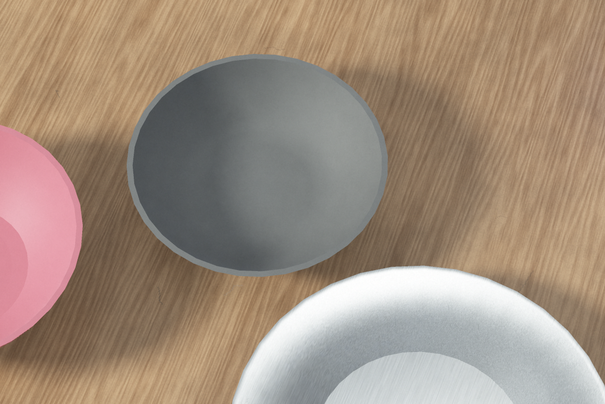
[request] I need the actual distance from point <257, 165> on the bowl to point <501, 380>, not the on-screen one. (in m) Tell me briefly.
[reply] Looks like 0.17 m.
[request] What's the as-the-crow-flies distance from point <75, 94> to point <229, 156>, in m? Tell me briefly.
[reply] Around 0.094 m.
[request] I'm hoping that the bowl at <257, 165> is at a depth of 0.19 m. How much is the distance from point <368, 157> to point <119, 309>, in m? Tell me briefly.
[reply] About 0.146 m, straight-line.
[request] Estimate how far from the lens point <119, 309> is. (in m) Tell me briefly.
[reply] 0.775 m or so.
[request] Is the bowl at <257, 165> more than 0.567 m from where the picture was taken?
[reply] yes
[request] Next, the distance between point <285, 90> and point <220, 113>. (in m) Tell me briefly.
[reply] The distance is about 0.037 m.
